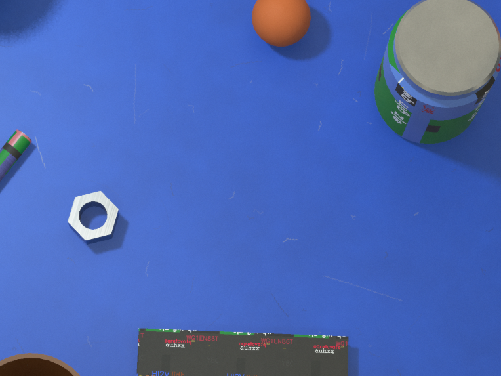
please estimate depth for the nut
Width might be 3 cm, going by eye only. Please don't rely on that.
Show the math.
Real span ≈ 3.7 cm
Edges: (68, 224), (119, 211)
Span in the image = √((119 - 68)² + (224 - 211)²) = 53 px
Focal length ≈ 1840 px
Distance = focal length × real span / span in the image = 1840 × 3.7 / 53 = 128.5 cm
